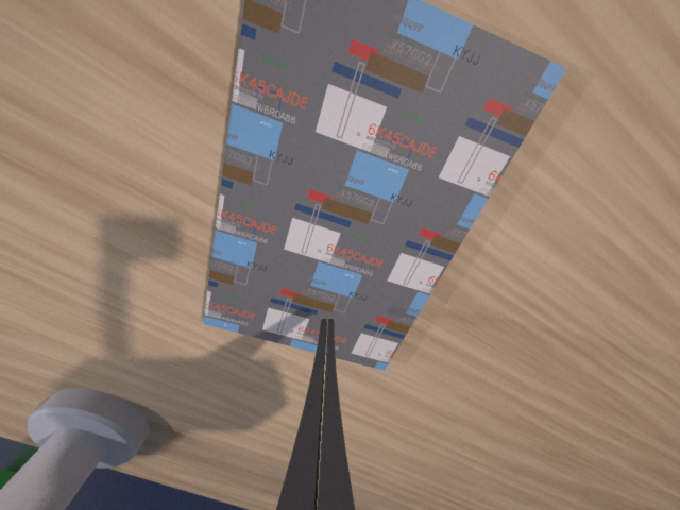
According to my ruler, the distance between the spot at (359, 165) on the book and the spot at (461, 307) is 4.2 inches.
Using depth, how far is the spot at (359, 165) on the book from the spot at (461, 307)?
I get 4.2 inches.
